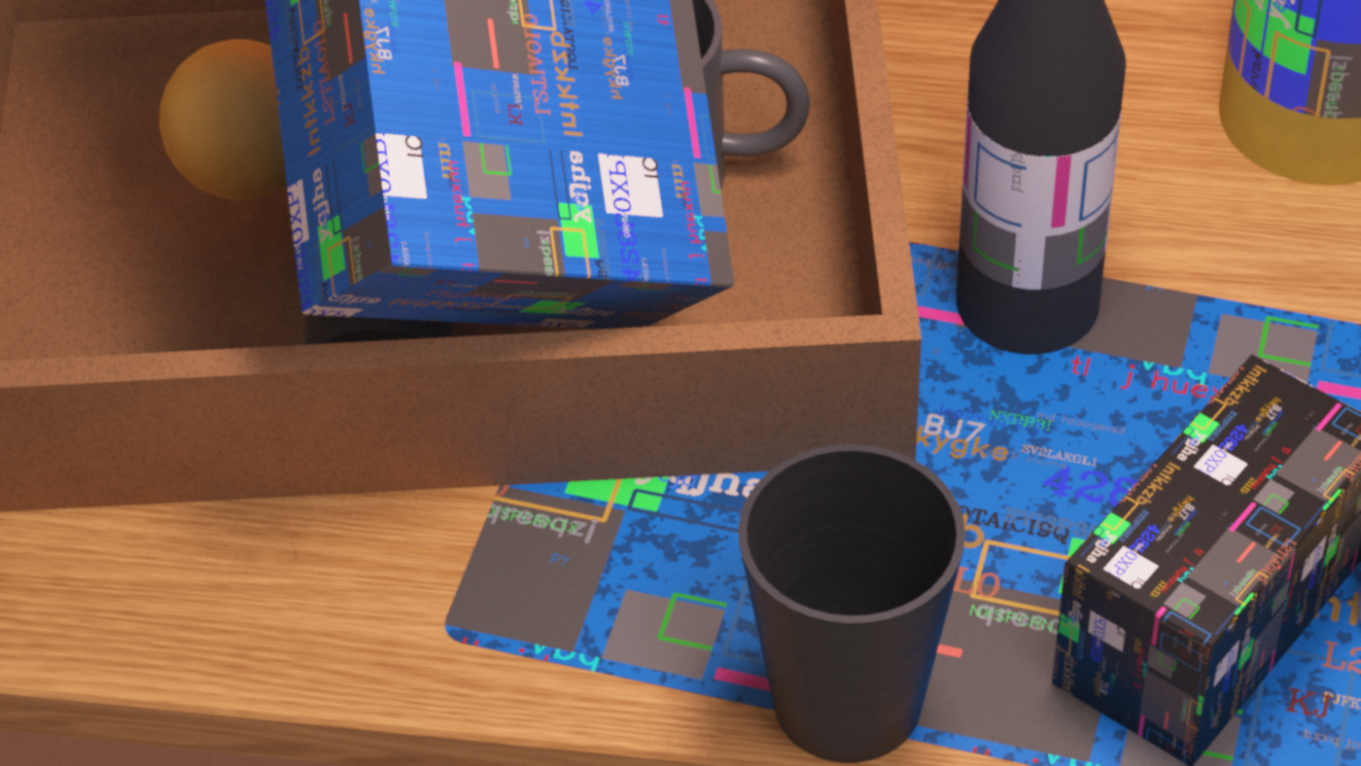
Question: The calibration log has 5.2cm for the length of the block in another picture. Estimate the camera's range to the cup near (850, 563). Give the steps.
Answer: Physical size: about 7.4 cm
Endpoints: (755, 622), (955, 580)
Size in the image = sqrt((955 - 755)^2 + (622 - 580)^2) = 204 px
Focal length: about 3120 px
Distance = focal length * physical size / size in the image = 3120 * 7.4 / 204 = 113.2 cm
